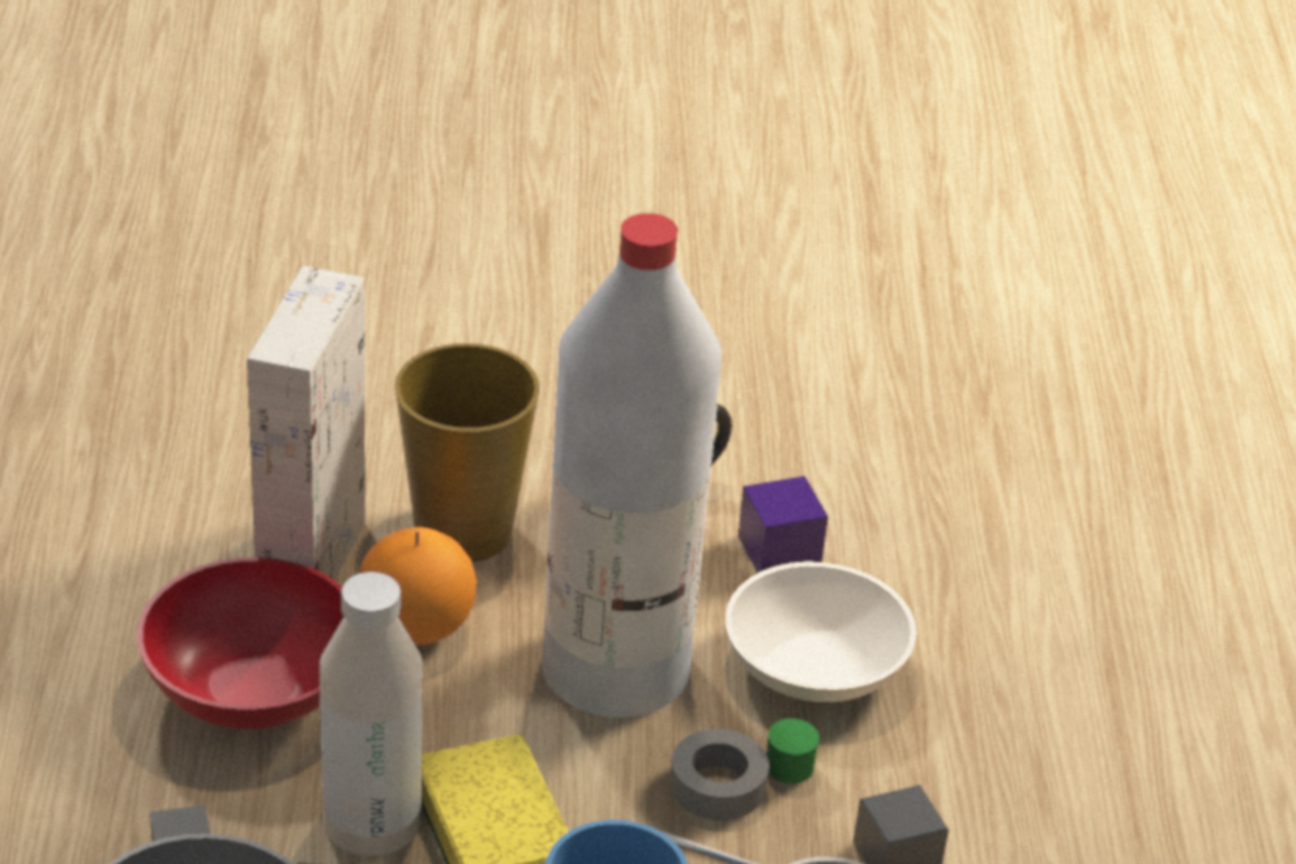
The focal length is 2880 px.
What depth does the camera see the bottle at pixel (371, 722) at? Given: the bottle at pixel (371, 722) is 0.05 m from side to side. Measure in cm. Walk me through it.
Physical size = 5.0 cm (your figure)
Edge pixels: (322, 714), (421, 714)
Size in pixels = 421 - 322 = 99 px
Distance = focal length * physical size / size in pixels = 2880 * 5.0 / 99 = 145.5 cm
